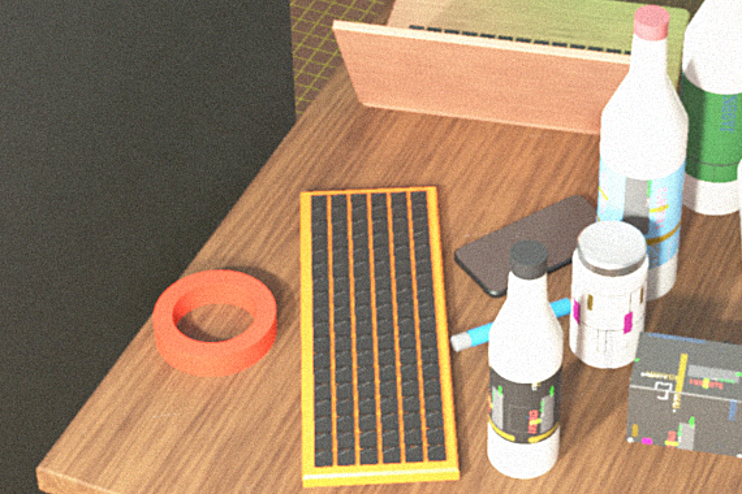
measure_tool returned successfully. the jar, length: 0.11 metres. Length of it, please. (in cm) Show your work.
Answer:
True size ≈ 11.0 cm (given)
Answer: 11.0 cm
